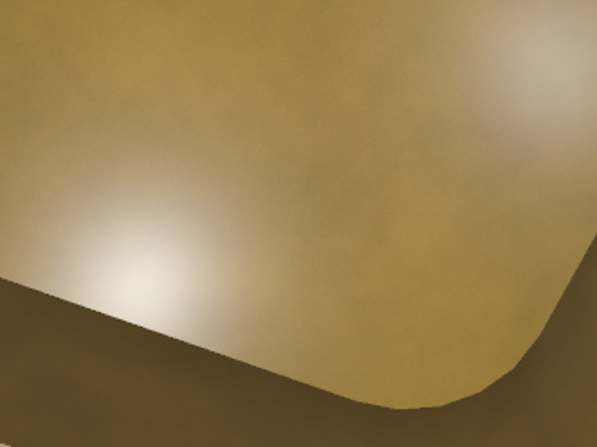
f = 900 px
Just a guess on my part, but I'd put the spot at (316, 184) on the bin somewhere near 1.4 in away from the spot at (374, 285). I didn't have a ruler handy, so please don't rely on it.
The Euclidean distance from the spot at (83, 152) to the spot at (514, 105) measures 5.6 in.
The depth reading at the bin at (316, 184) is 11.9 in.
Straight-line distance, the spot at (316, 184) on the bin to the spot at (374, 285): 1.7 in.
